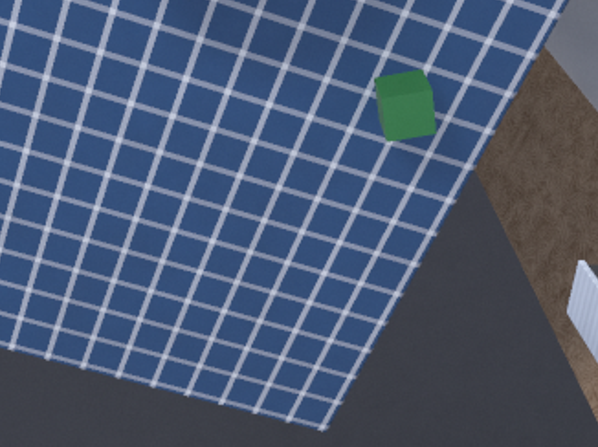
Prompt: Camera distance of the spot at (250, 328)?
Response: 552 mm.

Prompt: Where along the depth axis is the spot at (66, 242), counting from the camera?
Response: 509 mm.

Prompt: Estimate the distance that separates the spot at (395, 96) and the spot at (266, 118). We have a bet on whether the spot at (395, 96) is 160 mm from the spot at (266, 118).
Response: 69 mm.

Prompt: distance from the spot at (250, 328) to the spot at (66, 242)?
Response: 122 mm.

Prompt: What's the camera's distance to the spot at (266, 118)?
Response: 475 mm.

